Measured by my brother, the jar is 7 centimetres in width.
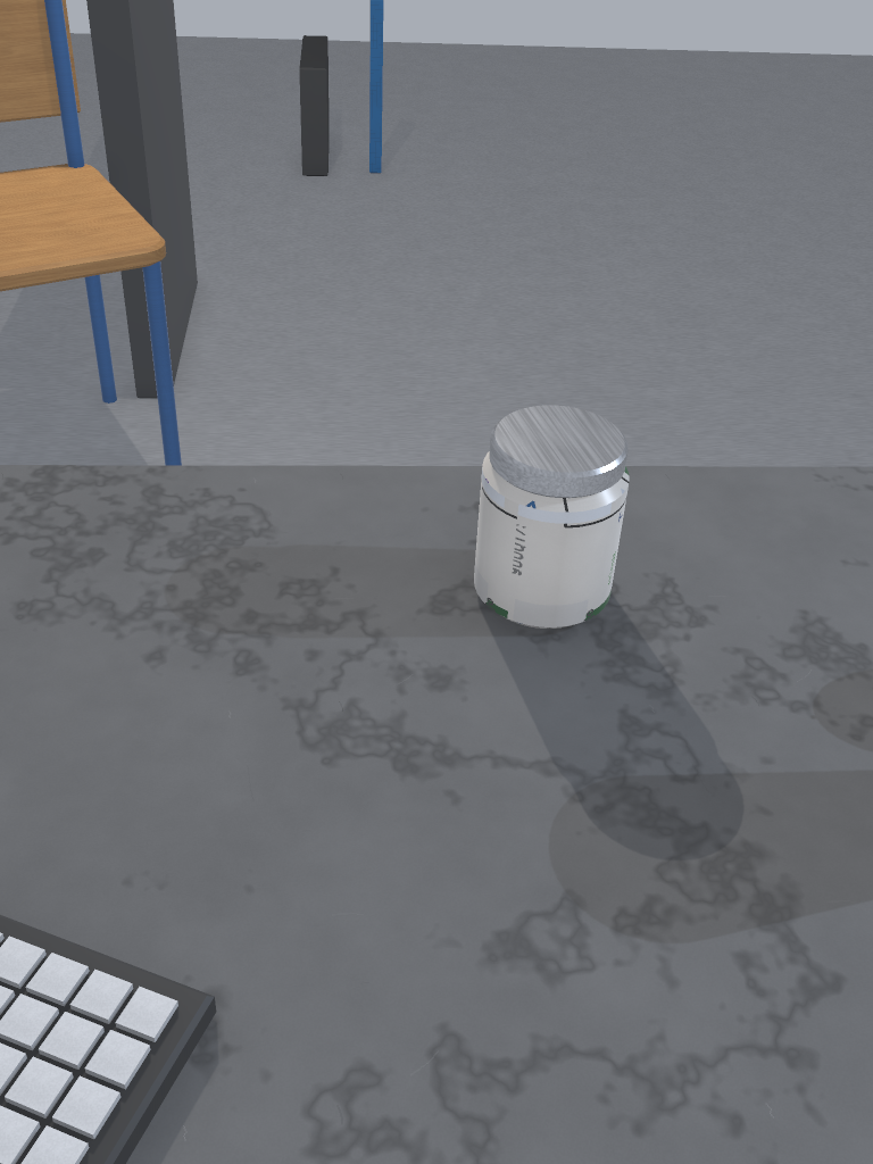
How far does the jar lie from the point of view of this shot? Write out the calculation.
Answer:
Actual size ~ 7.0 cm (as stated)
Edges: (478, 511), (621, 522)
Size in pixels = sqrt((621 - 478)**2 + (522 - 511)**2) = 143 px
Focal length ~ 1200 px
Distance from the camera = focal length * actual size / size in pixels = 1200 * 7.0 / 143 = 58.7 cm
